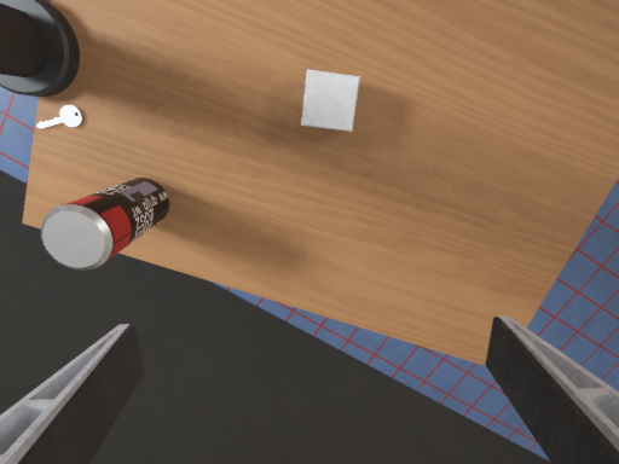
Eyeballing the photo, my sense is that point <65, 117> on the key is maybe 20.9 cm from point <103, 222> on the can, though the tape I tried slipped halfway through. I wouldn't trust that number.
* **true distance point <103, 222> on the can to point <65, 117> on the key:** 17.4 cm
